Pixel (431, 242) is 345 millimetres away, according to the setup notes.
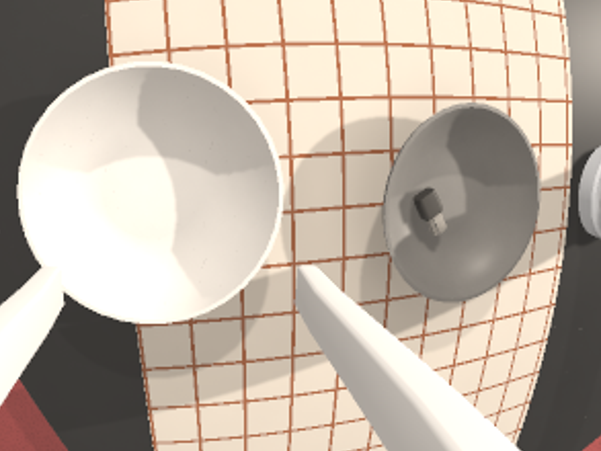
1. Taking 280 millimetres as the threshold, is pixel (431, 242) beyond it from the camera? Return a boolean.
true
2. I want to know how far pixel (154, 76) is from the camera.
243 millimetres
